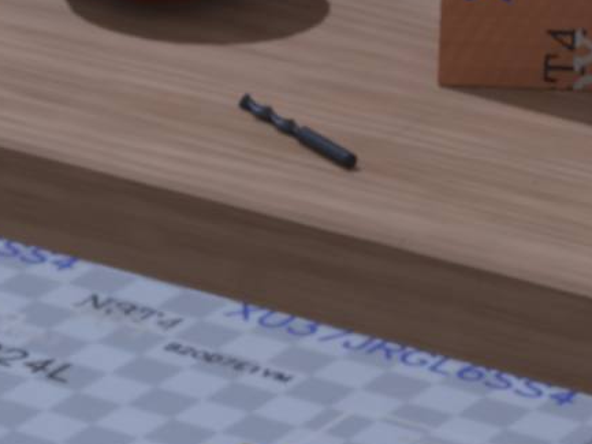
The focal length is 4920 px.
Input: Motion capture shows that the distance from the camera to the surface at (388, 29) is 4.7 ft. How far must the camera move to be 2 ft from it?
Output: 2.7 ft
